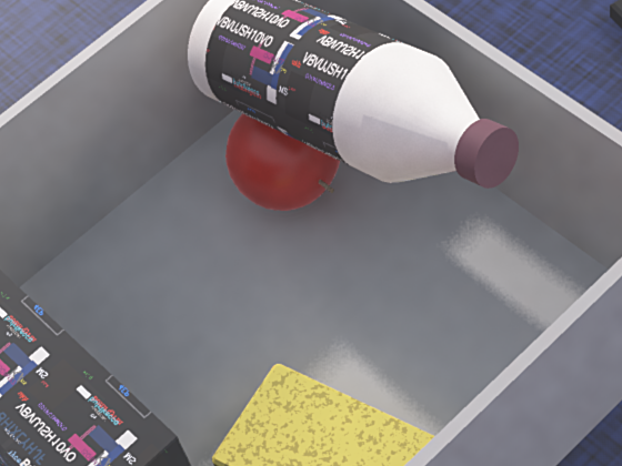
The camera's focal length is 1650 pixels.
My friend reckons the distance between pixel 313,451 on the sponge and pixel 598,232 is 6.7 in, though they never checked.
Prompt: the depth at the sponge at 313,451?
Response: 32.2 in

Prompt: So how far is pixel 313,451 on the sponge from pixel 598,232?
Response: 7.4 in

